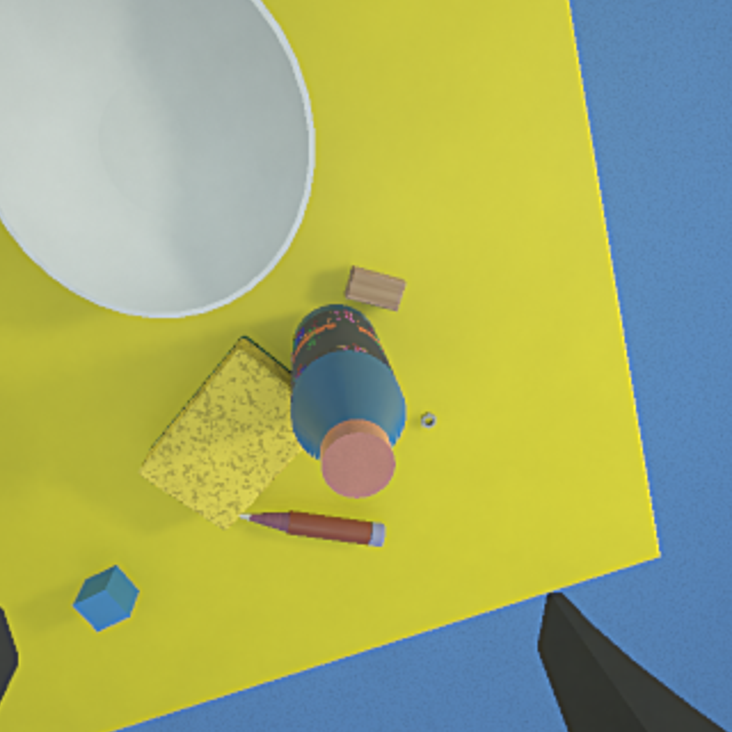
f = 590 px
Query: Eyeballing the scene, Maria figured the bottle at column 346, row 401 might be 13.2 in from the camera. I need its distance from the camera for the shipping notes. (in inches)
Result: About 10 in.
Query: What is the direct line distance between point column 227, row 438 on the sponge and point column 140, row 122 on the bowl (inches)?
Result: About 7.2 in.
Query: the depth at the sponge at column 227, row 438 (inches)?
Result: About 14.4 in.
